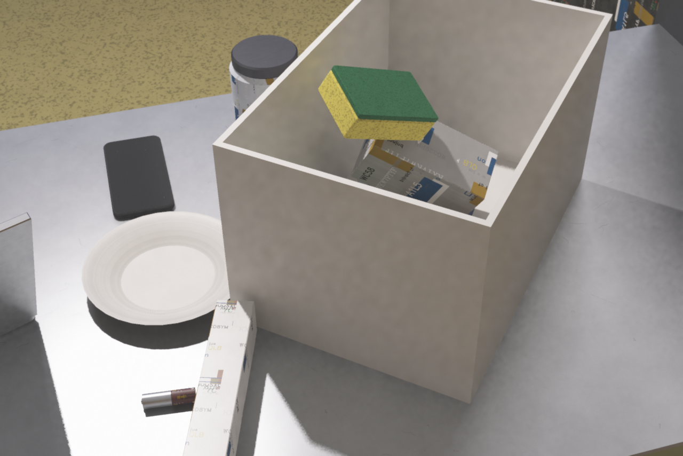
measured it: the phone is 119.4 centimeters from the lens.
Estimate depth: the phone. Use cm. 119.4
